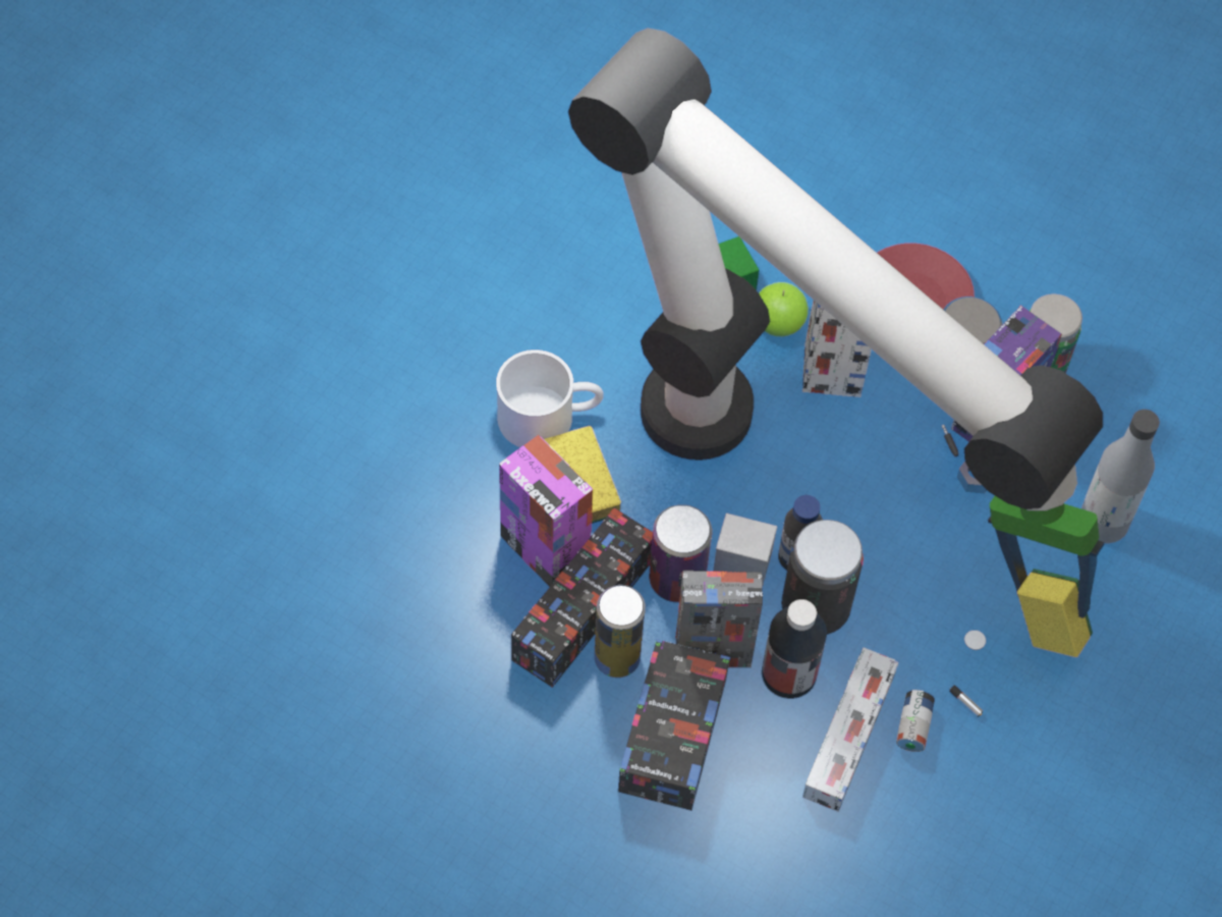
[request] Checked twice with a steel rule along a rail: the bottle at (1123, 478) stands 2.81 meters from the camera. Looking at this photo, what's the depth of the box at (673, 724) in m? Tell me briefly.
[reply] Depth: 2.74 meters.
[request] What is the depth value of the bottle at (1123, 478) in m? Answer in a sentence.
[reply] You said it's 2.81 meters.
